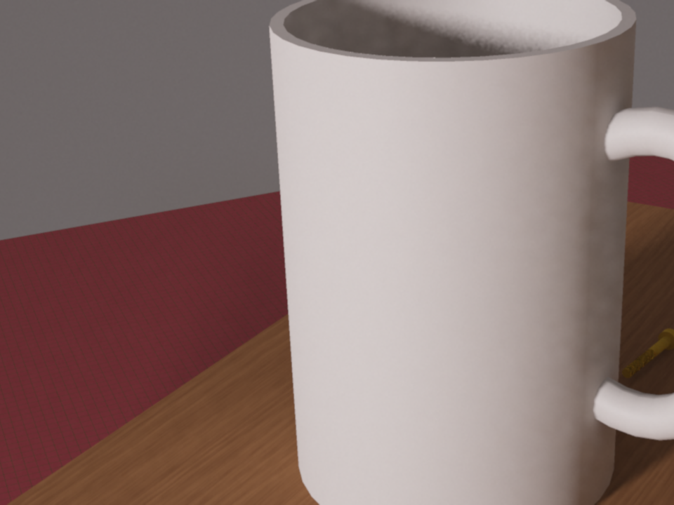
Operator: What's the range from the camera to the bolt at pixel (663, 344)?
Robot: 35.5 cm.
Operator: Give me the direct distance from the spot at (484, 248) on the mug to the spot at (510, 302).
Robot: 1.4 cm.
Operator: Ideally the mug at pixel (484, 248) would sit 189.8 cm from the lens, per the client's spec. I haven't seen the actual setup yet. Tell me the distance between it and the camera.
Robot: 25 cm.
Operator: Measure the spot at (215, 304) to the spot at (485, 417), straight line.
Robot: 398.6 cm.
